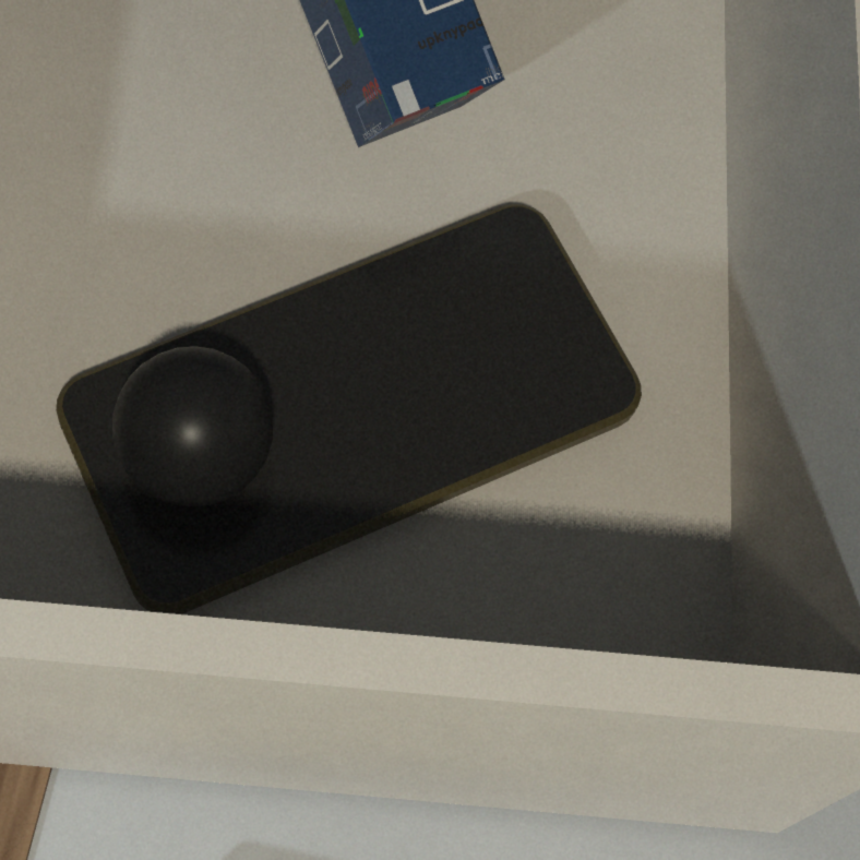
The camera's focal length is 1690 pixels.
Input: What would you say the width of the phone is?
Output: 75 mm
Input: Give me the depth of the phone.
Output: 477 mm
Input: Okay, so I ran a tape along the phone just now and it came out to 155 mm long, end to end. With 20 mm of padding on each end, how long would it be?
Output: 195 mm
